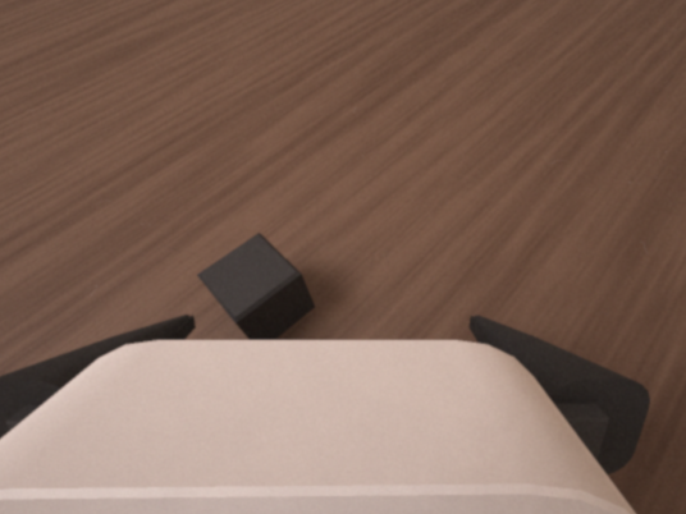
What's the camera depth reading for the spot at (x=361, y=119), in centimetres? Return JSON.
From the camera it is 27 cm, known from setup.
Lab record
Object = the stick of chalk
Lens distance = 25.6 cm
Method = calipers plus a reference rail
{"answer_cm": 27}

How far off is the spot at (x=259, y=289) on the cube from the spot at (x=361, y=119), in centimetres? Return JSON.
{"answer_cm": 17}

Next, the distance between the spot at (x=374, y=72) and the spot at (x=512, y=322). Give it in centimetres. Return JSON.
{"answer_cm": 23.8}

